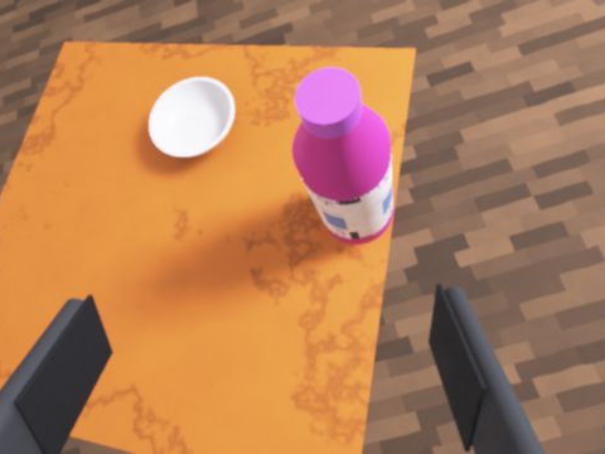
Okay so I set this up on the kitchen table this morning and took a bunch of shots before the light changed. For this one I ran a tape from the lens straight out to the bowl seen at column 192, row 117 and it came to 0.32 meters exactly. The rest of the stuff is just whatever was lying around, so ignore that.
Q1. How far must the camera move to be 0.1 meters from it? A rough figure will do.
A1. 0.22 meters.

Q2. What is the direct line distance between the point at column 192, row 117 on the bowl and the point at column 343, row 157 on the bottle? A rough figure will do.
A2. Around 0.18 meters.

